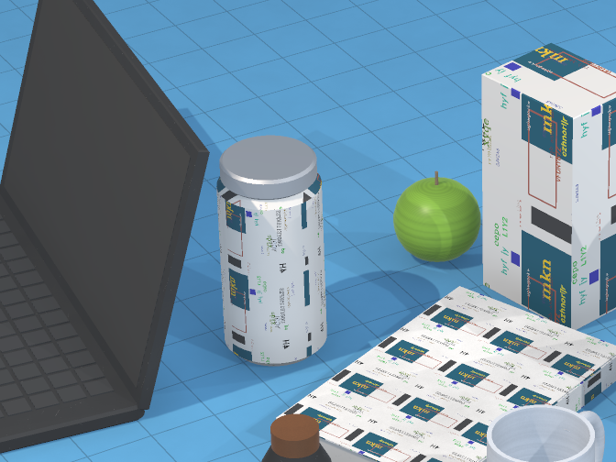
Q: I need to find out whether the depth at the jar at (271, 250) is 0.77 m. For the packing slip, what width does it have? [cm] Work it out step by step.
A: Depth ≈ 235.5 cm
Edge pixels: (220, 253), (323, 248)
Size in pixels = sqrt((323 - 220)^2 + (253 - 248)^2) = 103 px
Focal length ≈ 3520 px
Actual size = depth * size in pixels / focal length = 235.5 * 103 / 3520 = 6.9 cm
